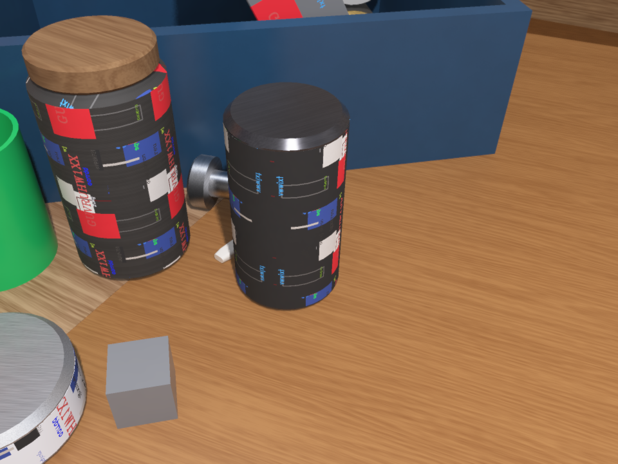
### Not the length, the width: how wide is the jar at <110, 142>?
72 millimetres

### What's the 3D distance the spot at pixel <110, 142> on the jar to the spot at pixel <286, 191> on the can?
96 millimetres

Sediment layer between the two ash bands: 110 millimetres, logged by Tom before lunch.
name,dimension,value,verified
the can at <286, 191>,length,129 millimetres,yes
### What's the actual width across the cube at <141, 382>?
32 millimetres

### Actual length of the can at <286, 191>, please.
129 millimetres

